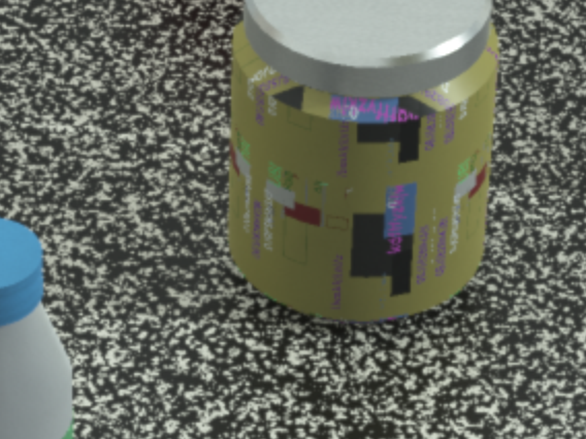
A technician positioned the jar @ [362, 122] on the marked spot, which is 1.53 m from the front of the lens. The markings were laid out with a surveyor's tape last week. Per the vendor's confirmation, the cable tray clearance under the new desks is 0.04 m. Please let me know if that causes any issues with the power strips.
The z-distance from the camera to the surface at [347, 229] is 1.56 m.
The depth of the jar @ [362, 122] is 1.53 m.
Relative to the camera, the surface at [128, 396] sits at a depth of 1.57 m.
